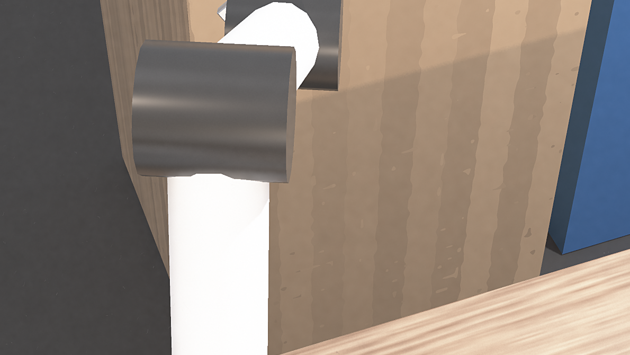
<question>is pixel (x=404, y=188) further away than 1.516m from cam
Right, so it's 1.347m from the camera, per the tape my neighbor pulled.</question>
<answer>no</answer>
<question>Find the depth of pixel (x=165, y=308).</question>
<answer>1.608m.</answer>
